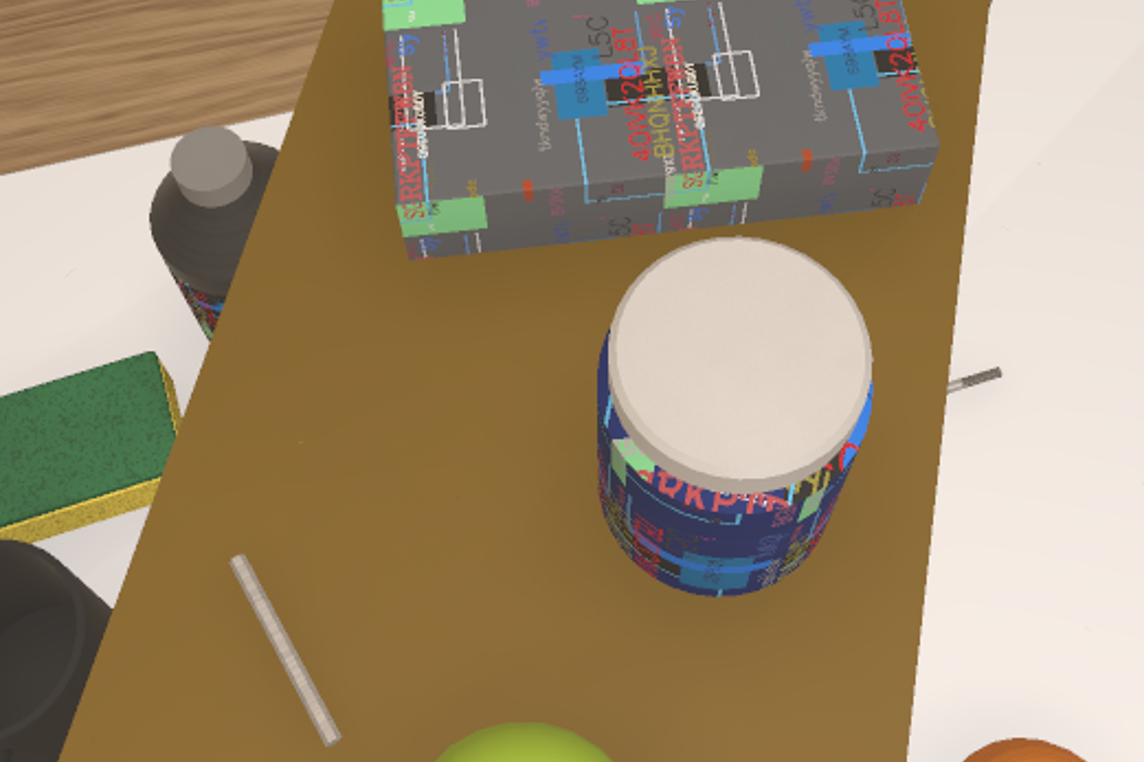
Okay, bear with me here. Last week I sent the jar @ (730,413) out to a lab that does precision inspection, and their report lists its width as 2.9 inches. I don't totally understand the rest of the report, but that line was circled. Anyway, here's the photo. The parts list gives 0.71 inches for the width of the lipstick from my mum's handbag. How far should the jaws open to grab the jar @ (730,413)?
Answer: 2.9 inches
